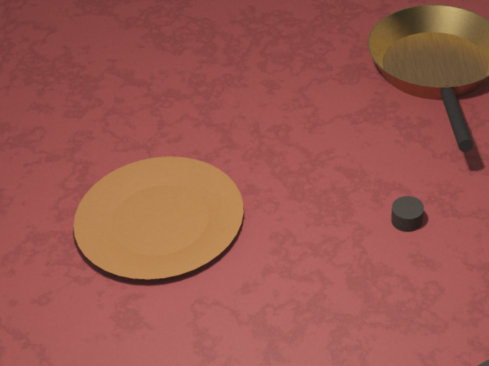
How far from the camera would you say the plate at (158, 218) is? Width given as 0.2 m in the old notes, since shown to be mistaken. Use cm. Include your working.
Real span: about 24.7 cm
Edge pixels: (75, 235), (241, 199)
Span in pixels = sqrt((241 - 75)^2 + (235 - 199)^2) = 170 px
Focal length: about 880 px
Distance = focal length * real span / span in pixels = 880 * 24.7 / 170 = 127.9 cm
